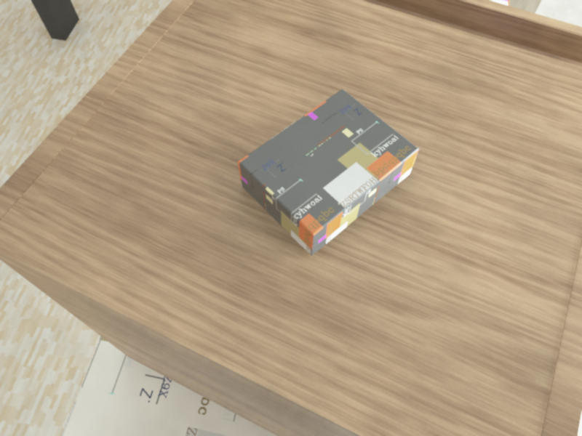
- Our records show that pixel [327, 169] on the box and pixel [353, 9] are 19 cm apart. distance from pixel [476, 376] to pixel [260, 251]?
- 14.1 cm
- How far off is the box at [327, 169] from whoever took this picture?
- 29 cm
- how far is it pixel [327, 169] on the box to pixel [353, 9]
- 19 cm
